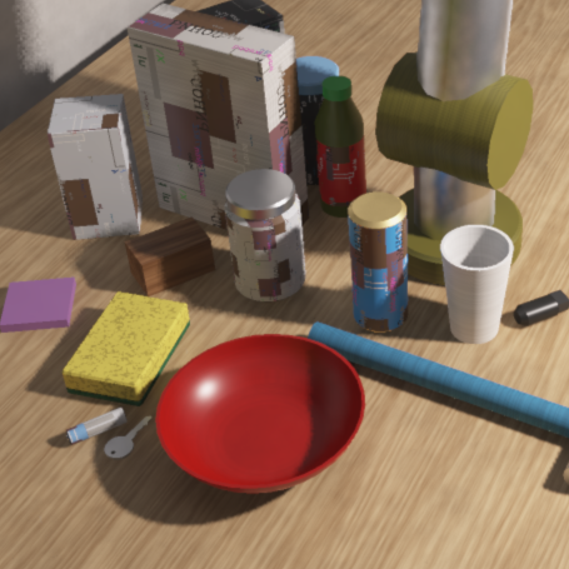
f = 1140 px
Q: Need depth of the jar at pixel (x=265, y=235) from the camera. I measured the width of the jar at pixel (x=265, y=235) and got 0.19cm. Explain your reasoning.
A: 0.19cm can't be right, so I'll go by the picture.
Real size ≈ 7.0 cm
Endpoints: (228, 238), (302, 231)
Apparent size = √((302 − 228)² + (238 − 231)²) = 74 px
Depth = focal length × real size / apparent size = 1140 × 7.0 / 74 = 107.8 cm
